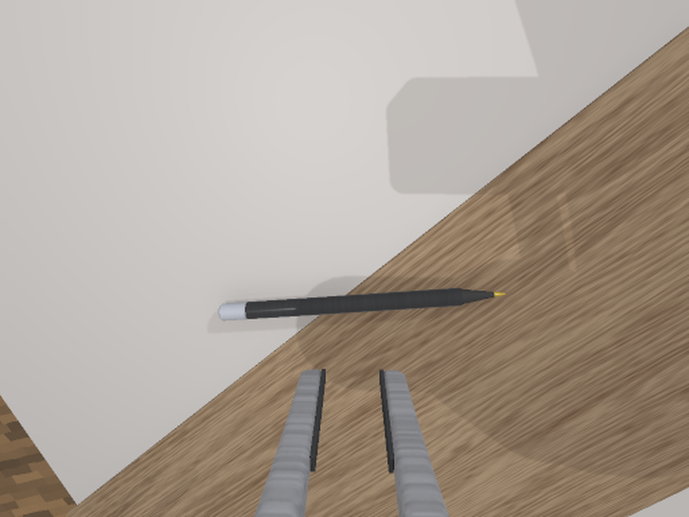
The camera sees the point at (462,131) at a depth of 17.8cm.
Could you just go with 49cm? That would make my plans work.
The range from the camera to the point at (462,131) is 17.8cm.
